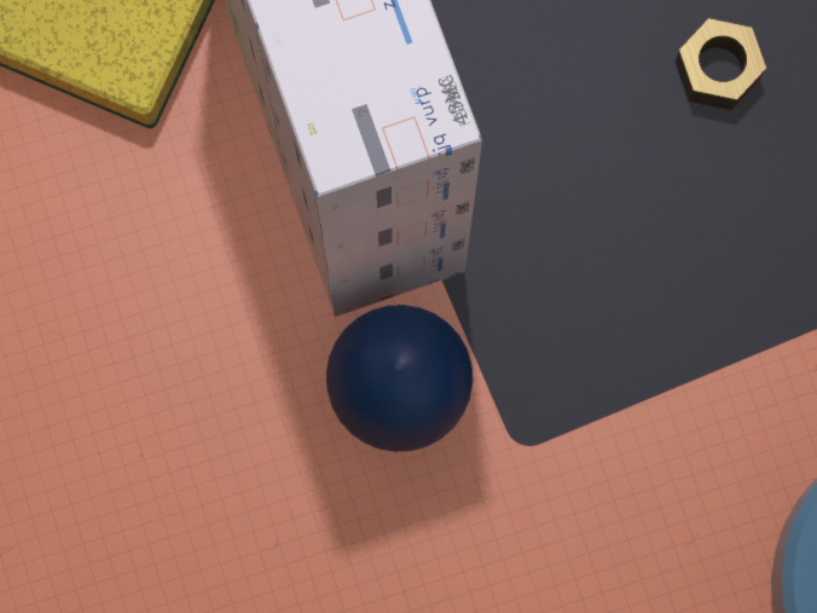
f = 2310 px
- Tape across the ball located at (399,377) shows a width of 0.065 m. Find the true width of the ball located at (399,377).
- 0.065 m
